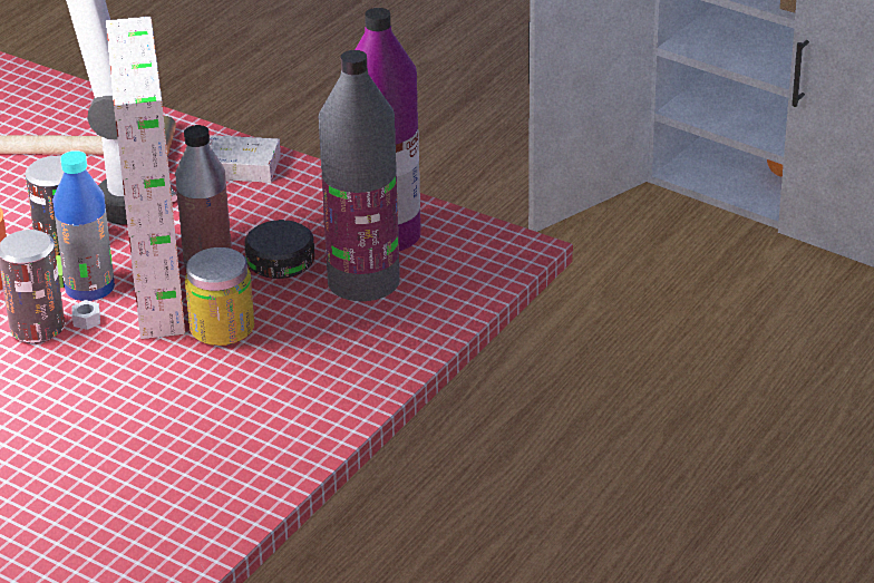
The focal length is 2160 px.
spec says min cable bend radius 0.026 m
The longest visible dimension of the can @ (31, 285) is 0.13 m.
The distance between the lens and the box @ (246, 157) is 2.82 m.
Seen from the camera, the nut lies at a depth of 2.56 m.
